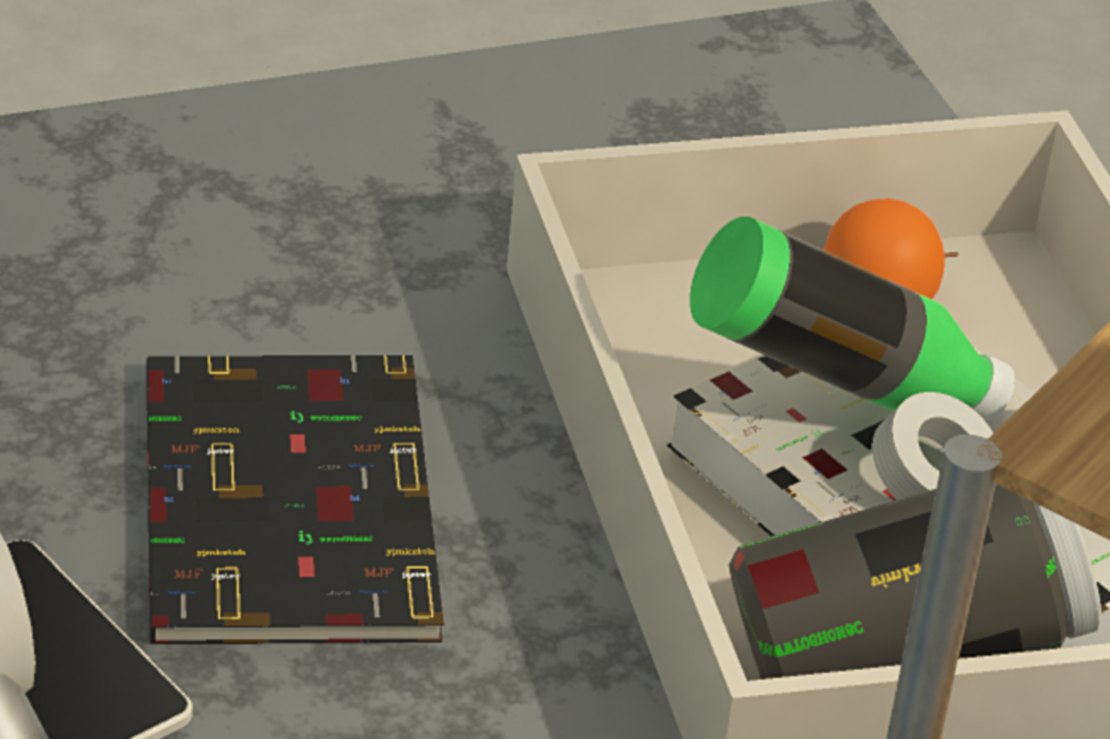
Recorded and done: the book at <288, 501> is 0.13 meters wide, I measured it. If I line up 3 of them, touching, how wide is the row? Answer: 0.39 meters
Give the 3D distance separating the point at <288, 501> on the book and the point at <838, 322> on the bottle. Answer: 0.26 meters
